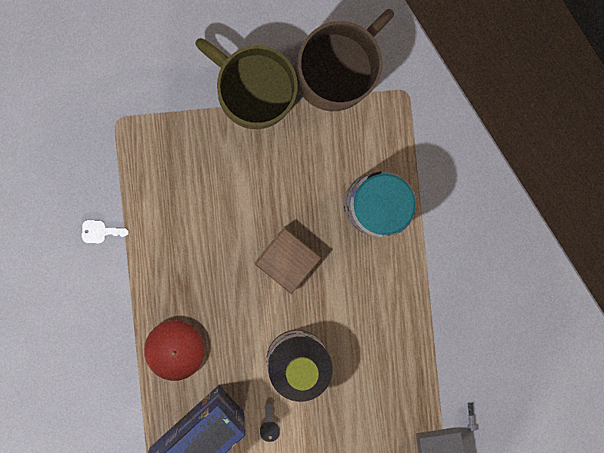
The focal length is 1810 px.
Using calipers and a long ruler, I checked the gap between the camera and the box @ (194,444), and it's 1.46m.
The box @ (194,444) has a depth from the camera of 1.46m.
